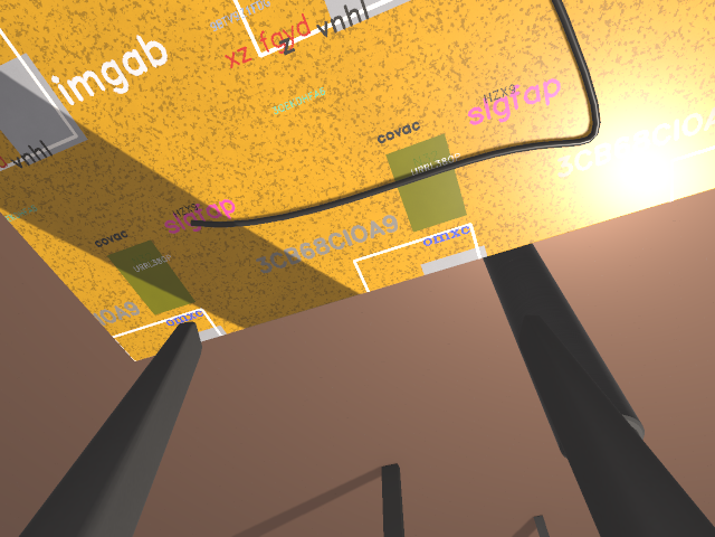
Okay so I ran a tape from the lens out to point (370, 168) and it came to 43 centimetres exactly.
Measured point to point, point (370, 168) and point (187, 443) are 207.4 centimetres apart.
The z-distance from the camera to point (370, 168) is 43 centimetres.
